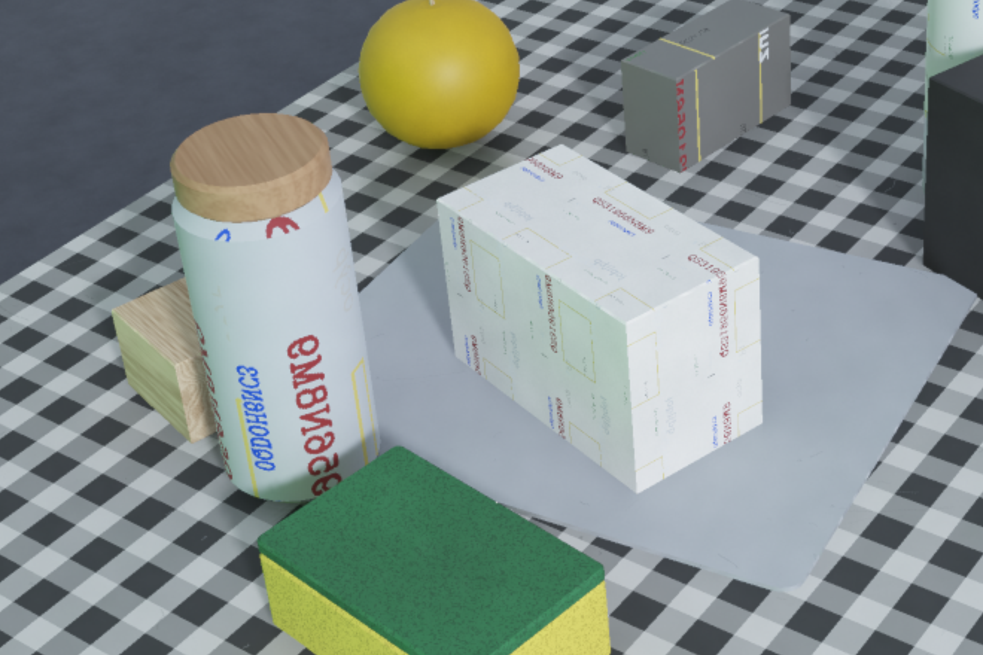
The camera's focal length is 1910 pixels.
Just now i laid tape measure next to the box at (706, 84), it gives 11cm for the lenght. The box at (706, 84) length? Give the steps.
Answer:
Actual size = 11.0 cm (your figure)
So the length is 11.0 cm.
